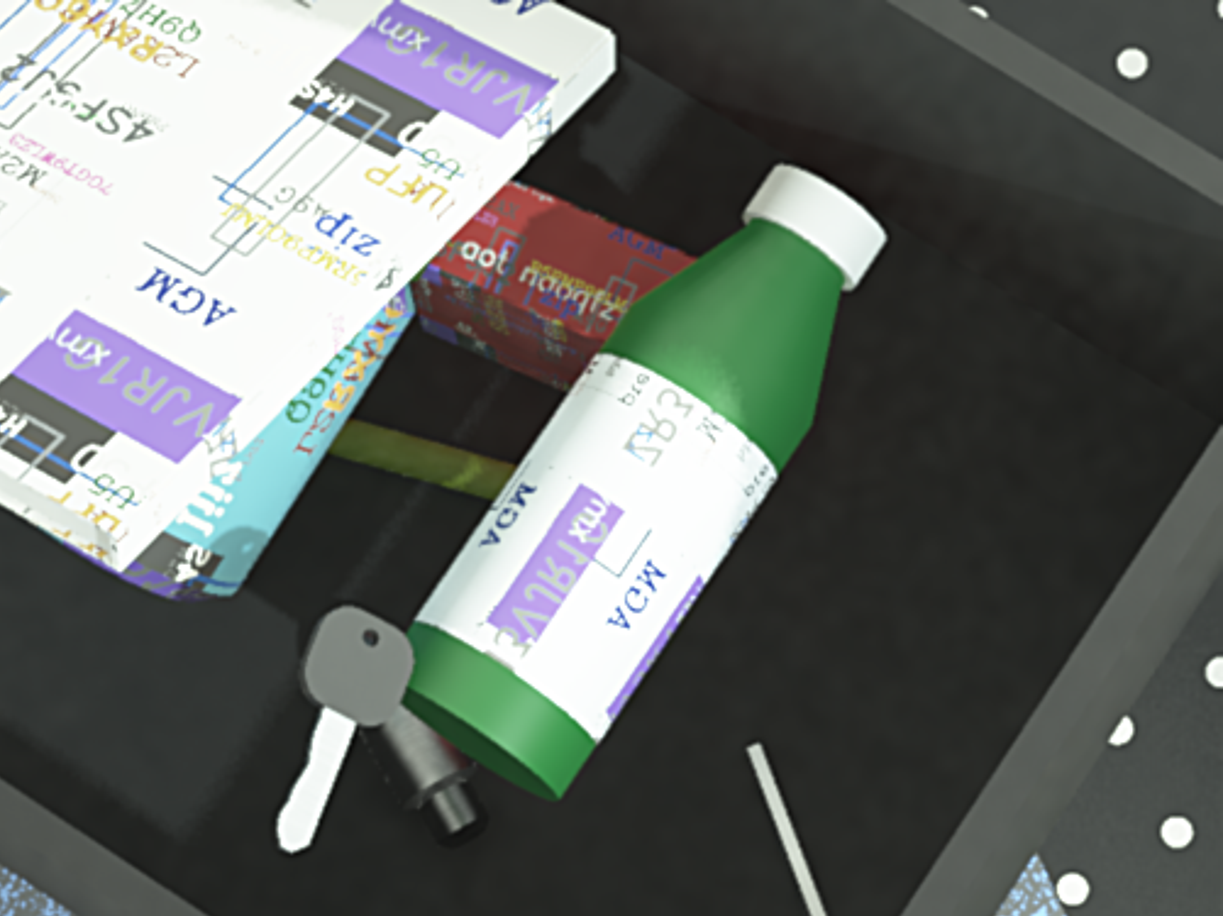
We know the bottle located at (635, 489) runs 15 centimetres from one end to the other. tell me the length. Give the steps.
Real size ≈ 15.0 cm (as stated)
There's nothing to calculate: the length is 15.0 cm.
